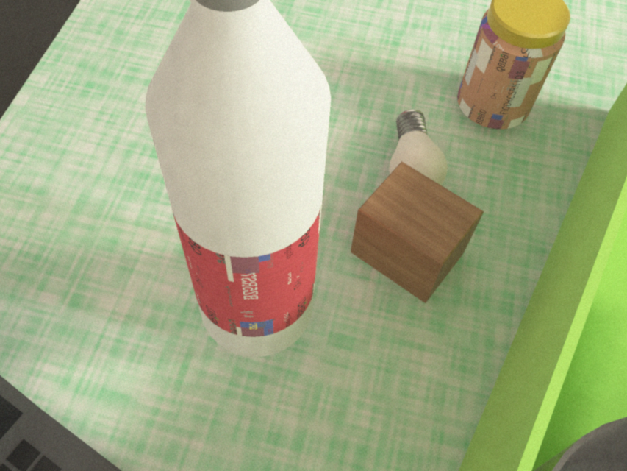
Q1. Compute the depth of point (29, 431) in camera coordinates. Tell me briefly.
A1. The depth is 43.5 centimeters.

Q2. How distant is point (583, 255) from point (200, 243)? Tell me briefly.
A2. Looks like 22.2 centimeters.

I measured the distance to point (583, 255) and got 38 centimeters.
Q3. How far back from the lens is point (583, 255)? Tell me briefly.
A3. 38 centimeters, as you mentioned.

